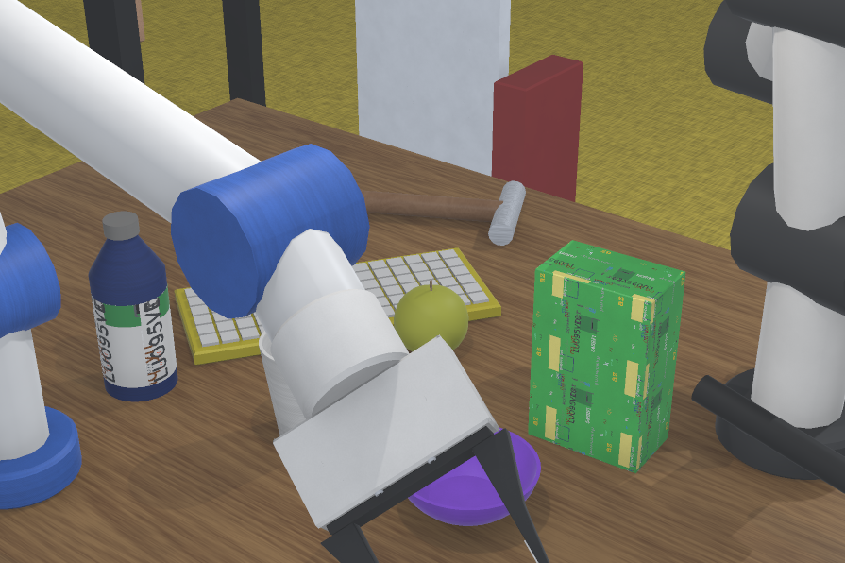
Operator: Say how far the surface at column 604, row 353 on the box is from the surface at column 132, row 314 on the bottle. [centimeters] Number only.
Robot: 40
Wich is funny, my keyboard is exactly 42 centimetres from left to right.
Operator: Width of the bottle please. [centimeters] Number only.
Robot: 6
